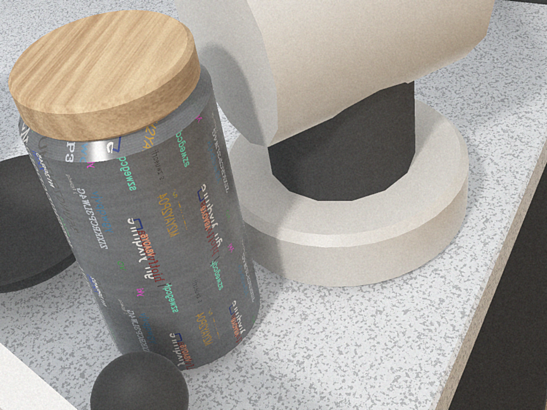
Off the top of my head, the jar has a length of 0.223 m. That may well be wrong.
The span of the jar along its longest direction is 0.155 m.
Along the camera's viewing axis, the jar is 0.263 m out.
